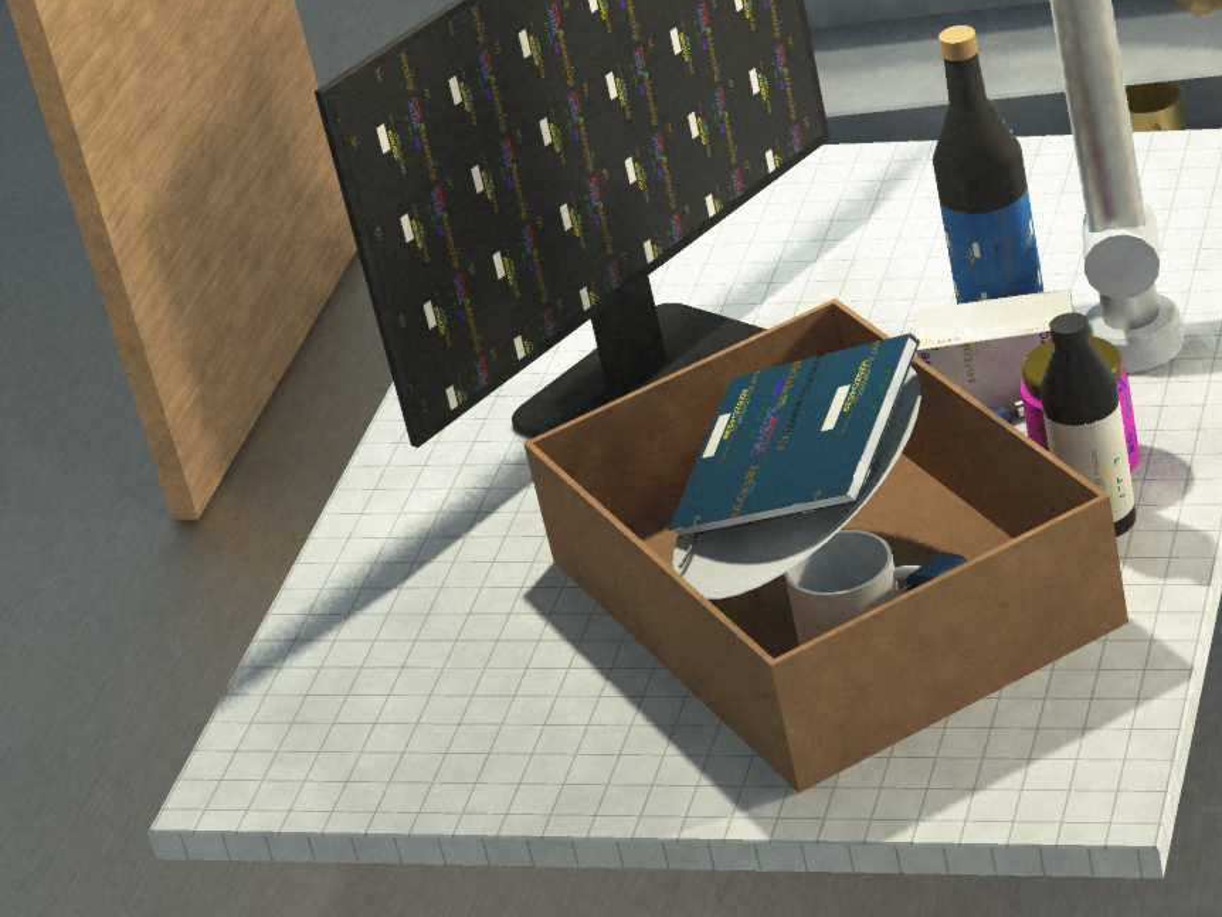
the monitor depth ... 10 feet
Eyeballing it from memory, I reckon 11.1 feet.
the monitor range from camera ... 10 feet
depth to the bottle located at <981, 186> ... 10 feet
